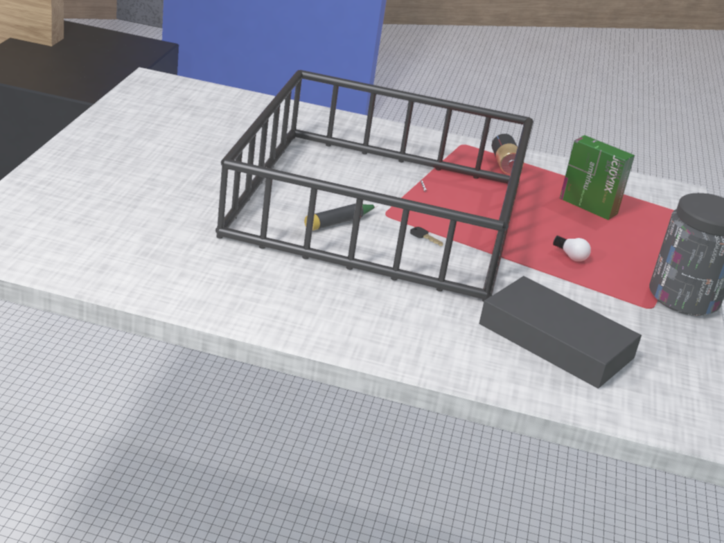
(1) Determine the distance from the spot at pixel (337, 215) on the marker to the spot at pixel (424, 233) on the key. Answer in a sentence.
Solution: Measured point to point, the spot at pixel (337, 215) on the marker and the spot at pixel (424, 233) on the key are 10.6 centimeters apart.
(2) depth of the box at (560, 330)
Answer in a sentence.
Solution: Measured from the camera, the box at (560, 330) is 107.9 centimeters away.
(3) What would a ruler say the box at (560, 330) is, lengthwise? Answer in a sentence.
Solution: The overall length of the box at (560, 330) works out to 15 centimeters.
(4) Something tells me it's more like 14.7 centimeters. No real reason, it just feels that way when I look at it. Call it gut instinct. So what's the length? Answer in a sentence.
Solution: Along its longest axis, the box at (560, 330) measures 15 centimeters.
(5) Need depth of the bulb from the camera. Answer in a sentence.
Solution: The bulb sits 124.9 centimeters from the camera.
